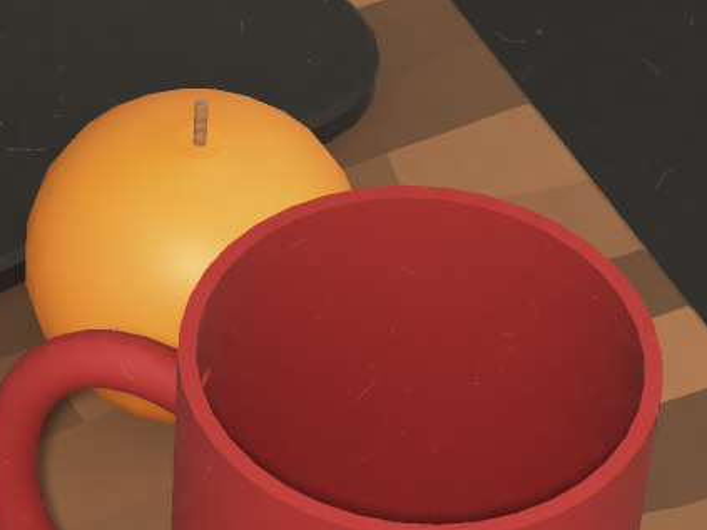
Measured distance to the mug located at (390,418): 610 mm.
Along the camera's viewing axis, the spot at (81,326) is 646 mm out.
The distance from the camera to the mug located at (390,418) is 610 mm.
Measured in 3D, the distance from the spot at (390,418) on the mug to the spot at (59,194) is 73 mm.
